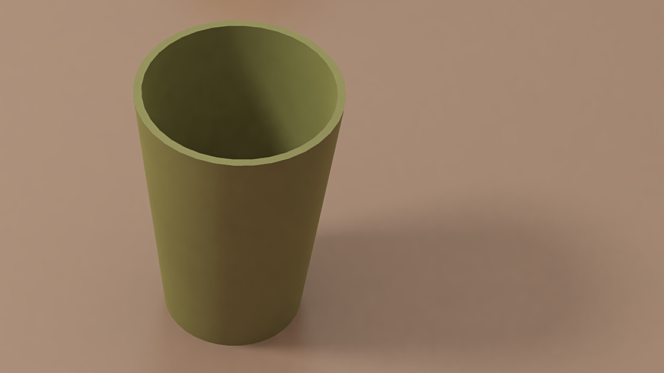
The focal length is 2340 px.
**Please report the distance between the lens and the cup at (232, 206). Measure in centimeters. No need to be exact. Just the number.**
83

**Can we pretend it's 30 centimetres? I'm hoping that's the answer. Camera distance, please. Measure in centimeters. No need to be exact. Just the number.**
83

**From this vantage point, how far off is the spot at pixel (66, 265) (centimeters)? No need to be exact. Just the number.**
92

